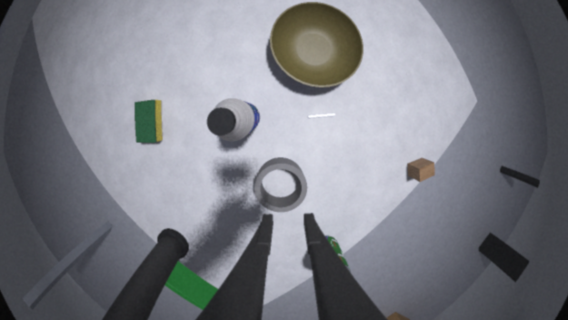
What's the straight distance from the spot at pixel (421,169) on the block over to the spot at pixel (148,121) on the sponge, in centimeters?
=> About 58.9 cm.
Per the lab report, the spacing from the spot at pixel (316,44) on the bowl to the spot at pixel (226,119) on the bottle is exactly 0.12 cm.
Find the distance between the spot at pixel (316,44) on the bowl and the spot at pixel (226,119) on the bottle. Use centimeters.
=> 0.12 cm can't be right. It looks like about 26.2 cm.
